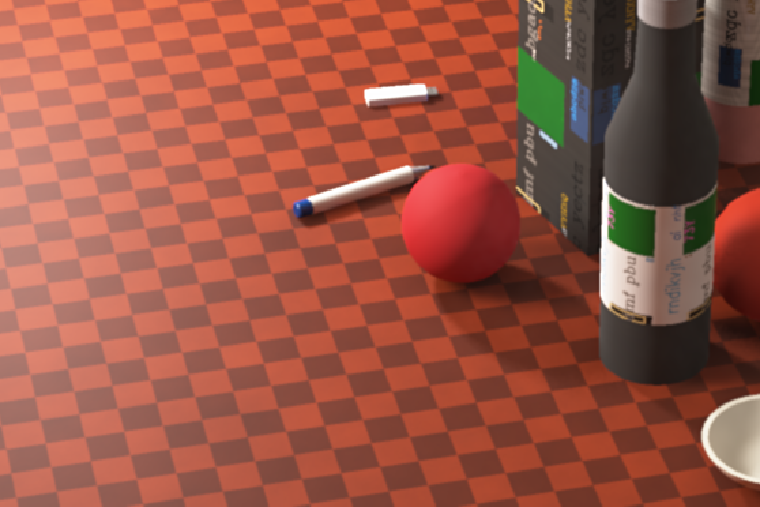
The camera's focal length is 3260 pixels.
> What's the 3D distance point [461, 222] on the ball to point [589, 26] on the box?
About 0.13 meters.
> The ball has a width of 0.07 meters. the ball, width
0.07 meters.
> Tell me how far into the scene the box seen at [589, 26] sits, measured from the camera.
About 1.92 meters.
